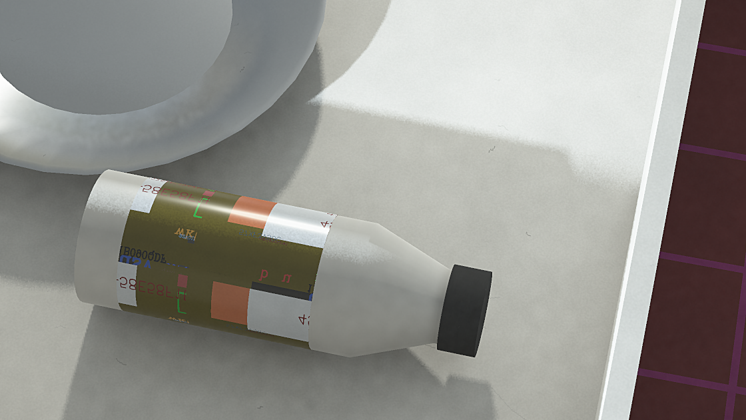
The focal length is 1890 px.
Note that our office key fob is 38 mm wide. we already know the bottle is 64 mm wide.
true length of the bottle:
192 mm.
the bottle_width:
64 mm.
